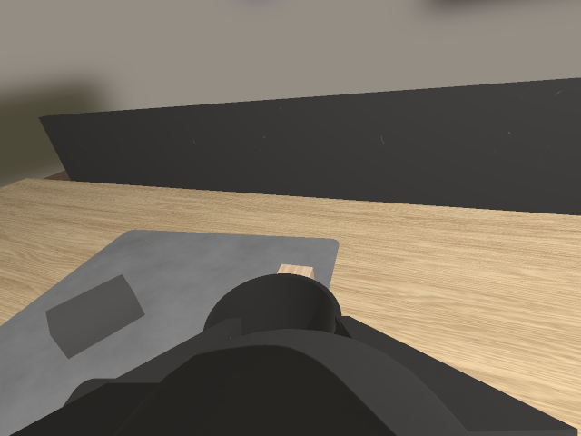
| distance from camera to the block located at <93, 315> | 10.5 inches. |
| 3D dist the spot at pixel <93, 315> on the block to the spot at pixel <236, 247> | 6.5 inches. |
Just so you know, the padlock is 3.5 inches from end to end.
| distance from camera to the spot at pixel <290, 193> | 24.4 inches. |
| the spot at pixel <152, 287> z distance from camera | 13.2 inches. |
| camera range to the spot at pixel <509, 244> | 12.7 inches. |
